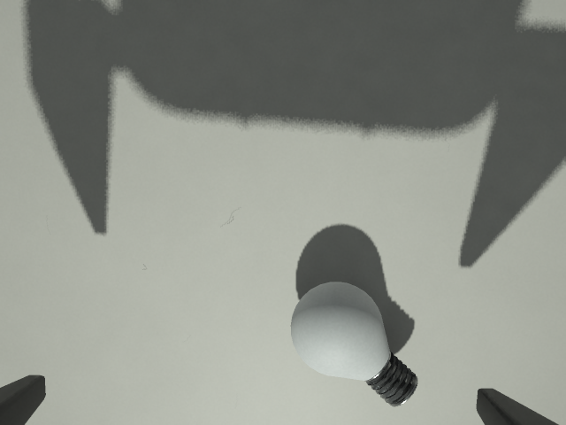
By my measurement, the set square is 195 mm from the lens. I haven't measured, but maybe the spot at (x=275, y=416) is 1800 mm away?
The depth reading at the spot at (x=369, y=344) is 136 mm.
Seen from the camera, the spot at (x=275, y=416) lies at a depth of 168 mm.
